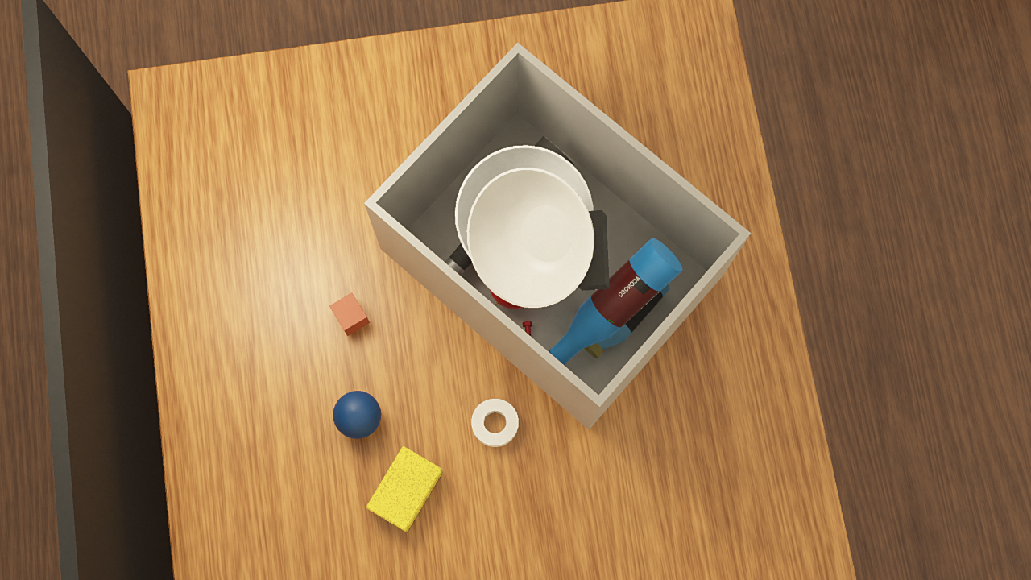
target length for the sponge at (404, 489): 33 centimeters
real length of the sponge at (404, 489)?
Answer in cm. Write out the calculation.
Distance from the camera ≈ 174.3 cm
Edge pixels: (386, 520), (423, 458)
Apparent size = √((423 − 386)² + (520 − 458)²) = 72 px
Focal length ≈ 1280 px
Actual size = distance from the camera × apparent size / focal length = 174.3 × 72 / 1280 = 9.8 cm
